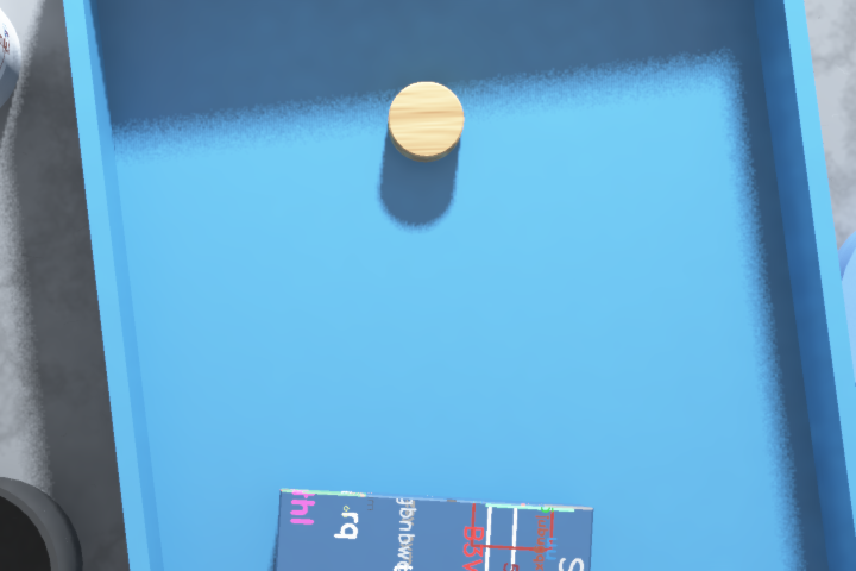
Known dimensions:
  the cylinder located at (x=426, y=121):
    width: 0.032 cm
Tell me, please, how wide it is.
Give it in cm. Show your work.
0.032 cm can't be right, so I'll go by the picture.
Depth ≈ 112.1 cm
Edge pixels: (388, 121), (463, 121)
Span in pixels = 463 - 388 = 75 px
Focal length ≈ 2630 px
Actual span = depth × span in pixels / focal length = 112.1 × 75 / 2630 = 3.2 cm
